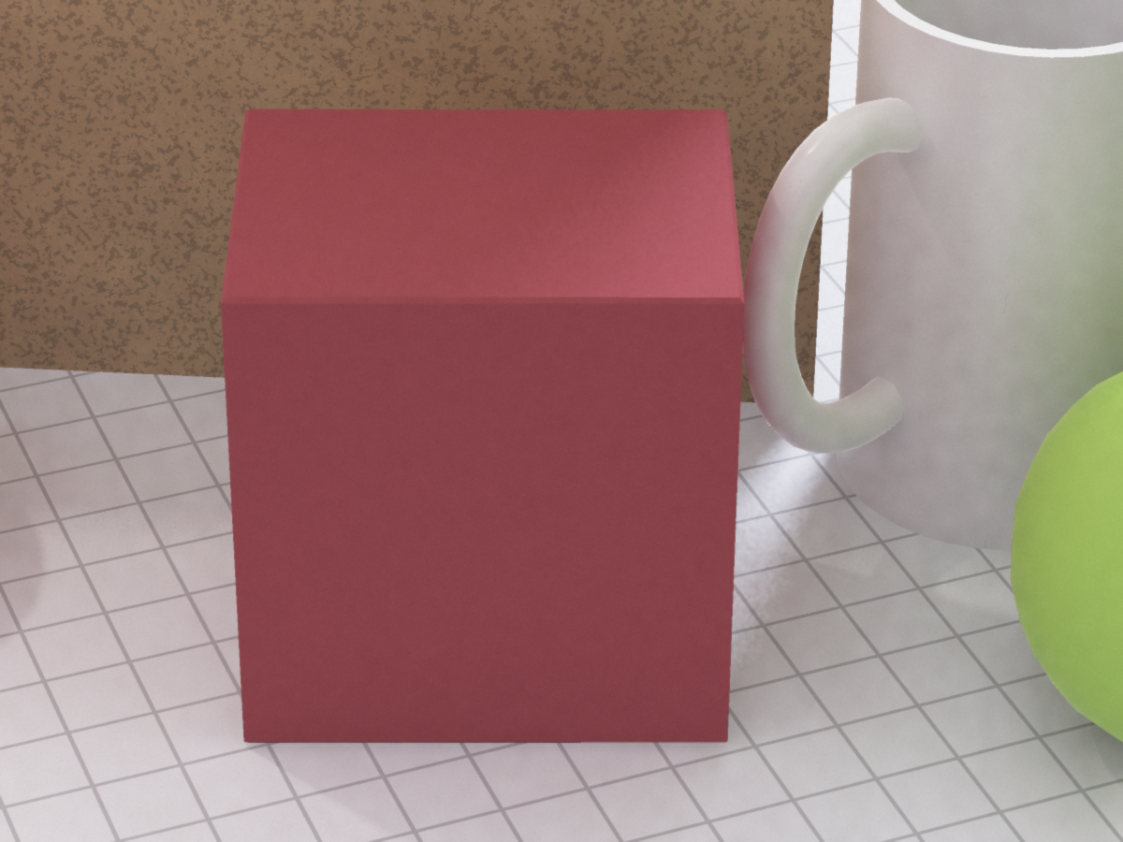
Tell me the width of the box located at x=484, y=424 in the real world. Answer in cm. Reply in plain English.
Around 8.8 centimeters, I'd say.

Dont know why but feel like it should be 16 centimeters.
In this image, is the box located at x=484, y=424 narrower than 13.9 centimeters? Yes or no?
yes

